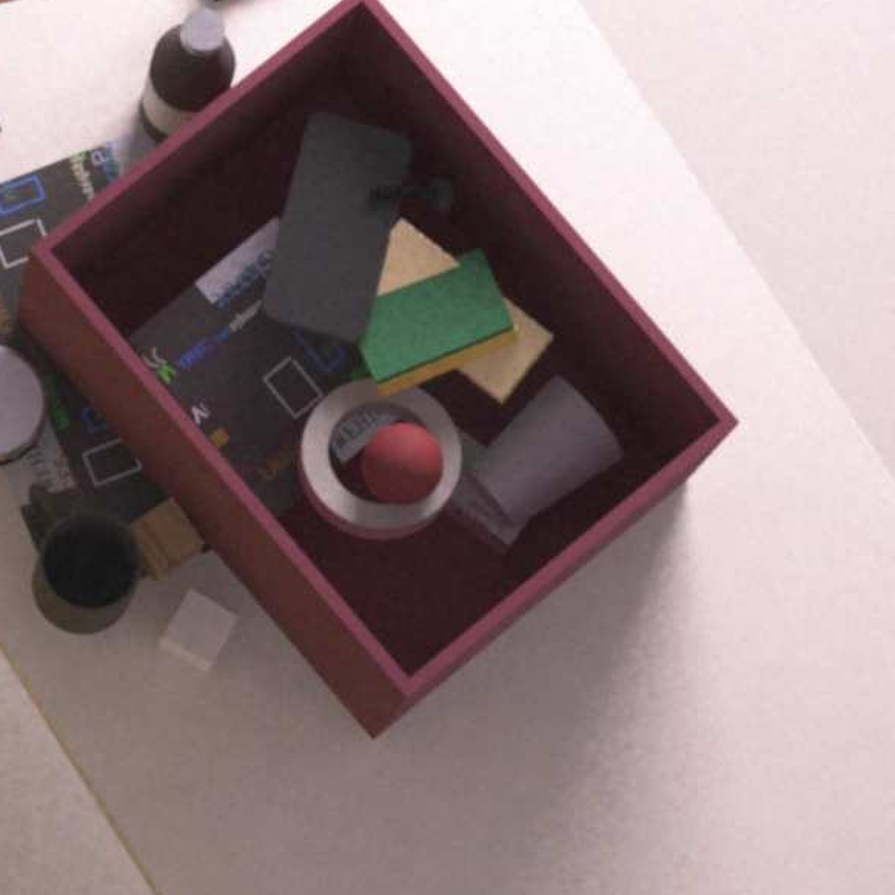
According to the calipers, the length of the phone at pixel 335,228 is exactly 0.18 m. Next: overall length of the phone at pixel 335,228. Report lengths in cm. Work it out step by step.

Real size = 18.0 cm (as stated)
So the length is 18.0 cm.
